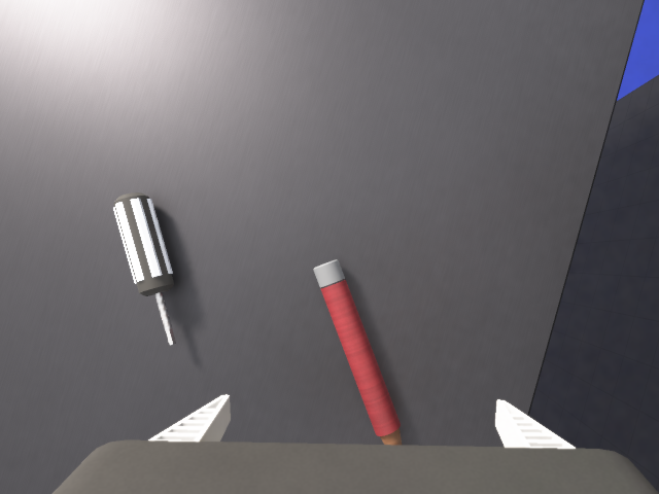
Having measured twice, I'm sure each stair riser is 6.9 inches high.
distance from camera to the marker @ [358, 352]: 10.9 inches
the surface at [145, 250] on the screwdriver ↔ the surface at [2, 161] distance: 5 inches
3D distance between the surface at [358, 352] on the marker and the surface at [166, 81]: 9 inches
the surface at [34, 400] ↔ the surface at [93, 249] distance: 4.3 inches
